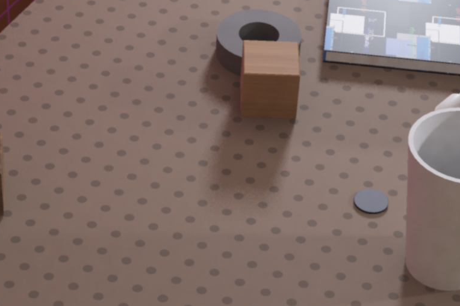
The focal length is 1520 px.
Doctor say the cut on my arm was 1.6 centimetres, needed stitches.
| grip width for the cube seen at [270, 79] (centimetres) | 4.3 |
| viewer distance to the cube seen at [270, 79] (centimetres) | 111.6 |
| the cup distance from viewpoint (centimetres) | 95 |
